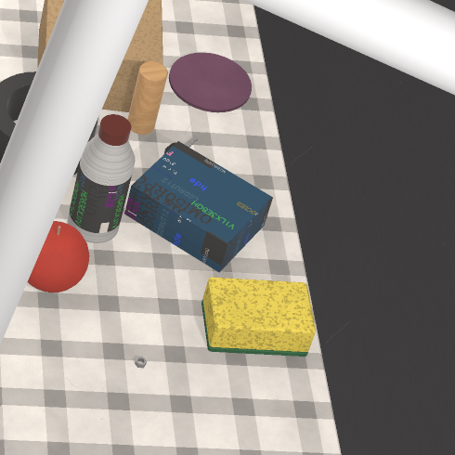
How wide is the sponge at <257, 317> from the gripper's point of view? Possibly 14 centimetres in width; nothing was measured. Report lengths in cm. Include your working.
Distance ≈ 188.4 cm
Opposite edges: (256, 353), (260, 280)
Apparent span = sqrt((260 - 256)^2 + (353 - 280)^2) = 73 px
Focal length ≈ 1970 px
True span = distance * apparent span / focal length = 188.4 * 73 / 1970 = 7.0 cm
